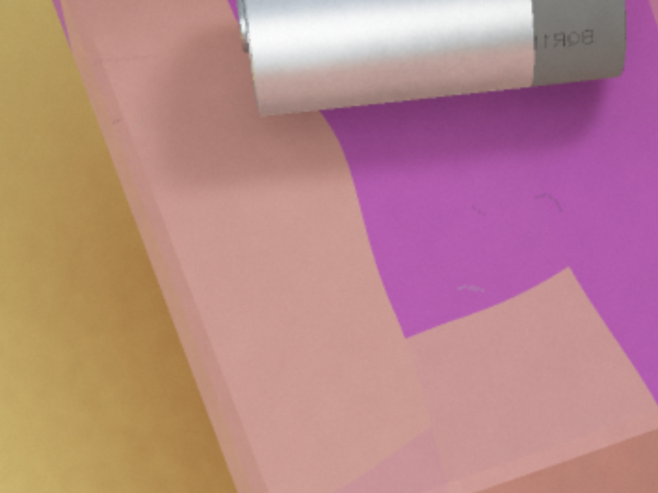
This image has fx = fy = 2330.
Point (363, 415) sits 36.2 centimetres from the camera.
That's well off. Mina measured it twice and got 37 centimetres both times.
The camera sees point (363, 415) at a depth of 37 centimetres.
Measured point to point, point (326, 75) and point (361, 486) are 6.9 centimetres apart.
